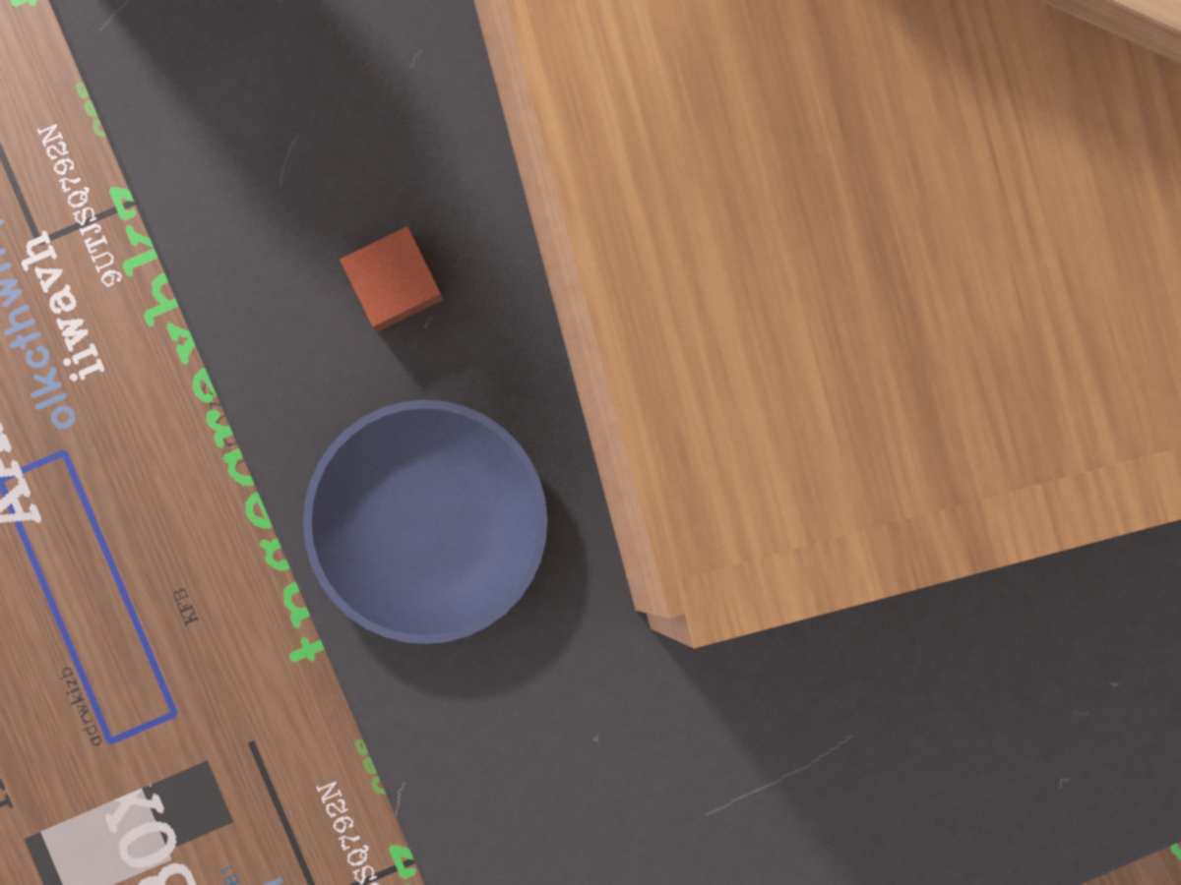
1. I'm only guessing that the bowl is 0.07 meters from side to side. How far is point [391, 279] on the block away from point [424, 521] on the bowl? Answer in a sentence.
Point [391, 279] on the block and point [424, 521] on the bowl are 0.09 meters apart.
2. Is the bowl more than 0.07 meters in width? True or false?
True.
